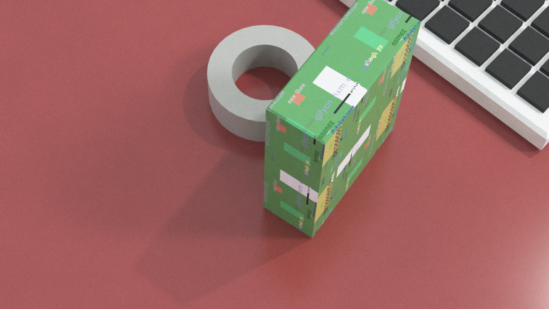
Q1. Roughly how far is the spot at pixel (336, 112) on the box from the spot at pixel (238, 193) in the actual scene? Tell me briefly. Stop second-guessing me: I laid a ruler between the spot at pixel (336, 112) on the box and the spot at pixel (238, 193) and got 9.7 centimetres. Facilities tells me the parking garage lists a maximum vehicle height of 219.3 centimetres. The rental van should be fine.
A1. It comes to 9.7 centimetres.

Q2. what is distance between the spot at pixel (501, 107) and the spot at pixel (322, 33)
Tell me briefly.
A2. It comes to 9.9 centimetres.

